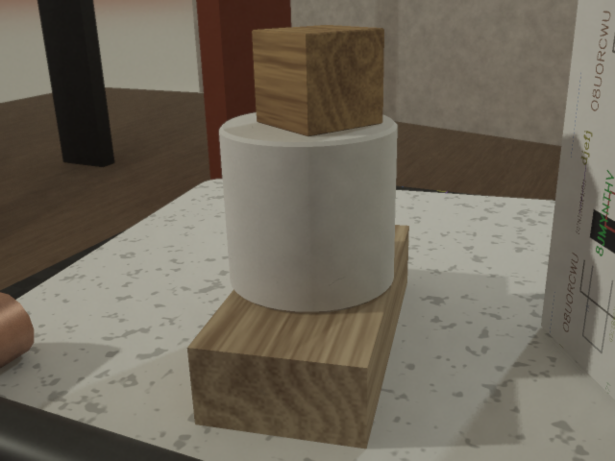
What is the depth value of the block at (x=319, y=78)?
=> 207 millimeters
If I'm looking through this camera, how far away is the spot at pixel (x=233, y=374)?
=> 206 millimeters
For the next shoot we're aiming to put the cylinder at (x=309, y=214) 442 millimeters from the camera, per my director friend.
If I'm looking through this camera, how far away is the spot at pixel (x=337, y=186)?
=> 210 millimeters
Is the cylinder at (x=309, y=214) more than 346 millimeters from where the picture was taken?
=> no
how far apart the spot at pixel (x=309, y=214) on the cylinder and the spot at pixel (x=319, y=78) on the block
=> 43 millimeters
